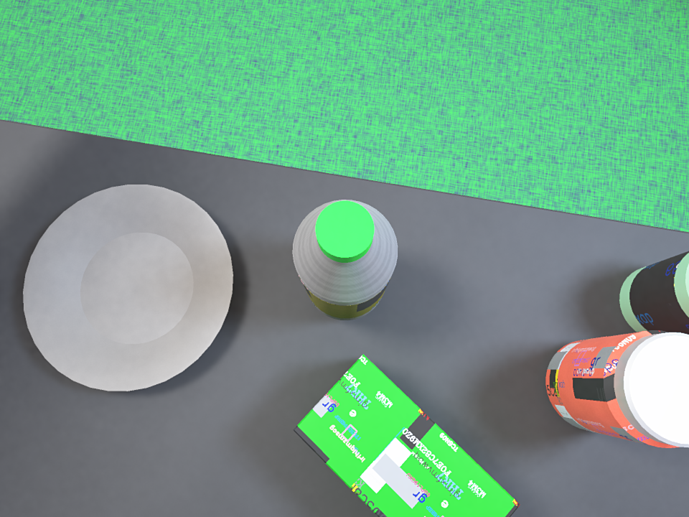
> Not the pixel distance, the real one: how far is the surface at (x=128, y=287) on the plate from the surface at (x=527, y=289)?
31 cm
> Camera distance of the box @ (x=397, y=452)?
32 cm
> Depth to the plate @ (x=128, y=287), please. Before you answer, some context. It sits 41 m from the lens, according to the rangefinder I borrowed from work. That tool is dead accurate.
About 41 cm, going by the photo. Is 41 m a typo?
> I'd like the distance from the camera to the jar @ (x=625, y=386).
29 cm
